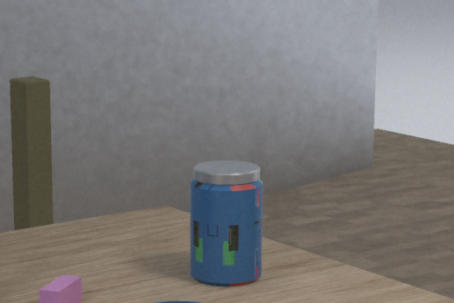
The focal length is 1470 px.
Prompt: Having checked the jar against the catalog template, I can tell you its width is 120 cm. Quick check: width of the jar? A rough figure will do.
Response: 120 cm can't be right. It looks like about 9 cm.

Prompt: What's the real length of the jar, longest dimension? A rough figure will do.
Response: Roughly 15 cm.

